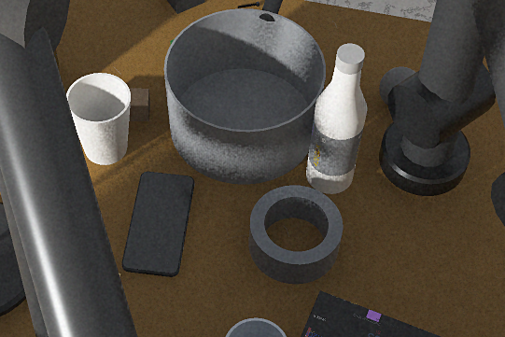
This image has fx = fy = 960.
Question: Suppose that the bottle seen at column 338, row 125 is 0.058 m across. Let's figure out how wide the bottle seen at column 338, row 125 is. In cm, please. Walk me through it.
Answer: Actual size ~ 5.8 cm, as given
Answer: 5.8 cm
